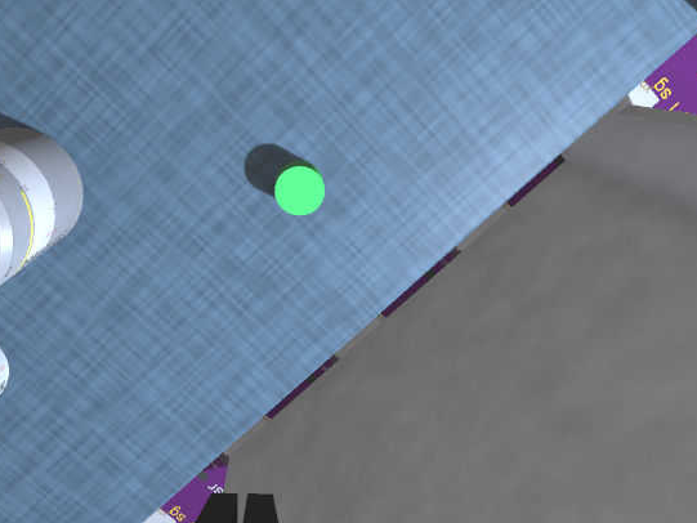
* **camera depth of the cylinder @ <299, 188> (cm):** 38.1
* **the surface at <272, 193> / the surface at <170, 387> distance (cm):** 14.8
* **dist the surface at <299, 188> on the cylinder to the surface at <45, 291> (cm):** 17.7
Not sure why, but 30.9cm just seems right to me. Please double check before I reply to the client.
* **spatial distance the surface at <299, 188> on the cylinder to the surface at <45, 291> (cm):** 17.7
